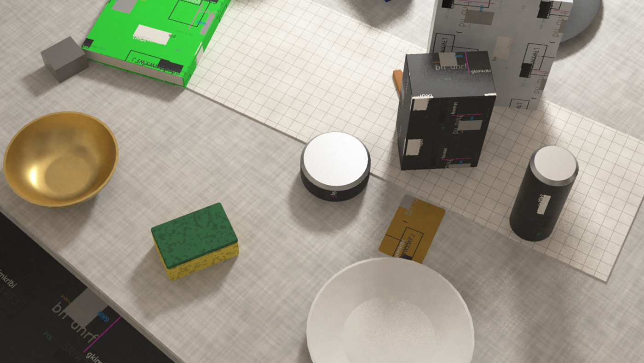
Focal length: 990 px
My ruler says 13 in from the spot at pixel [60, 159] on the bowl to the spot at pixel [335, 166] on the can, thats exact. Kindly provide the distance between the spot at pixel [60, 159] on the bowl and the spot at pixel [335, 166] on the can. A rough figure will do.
Straight line: 13 in.

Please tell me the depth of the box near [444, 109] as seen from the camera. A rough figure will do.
That's 43 in.

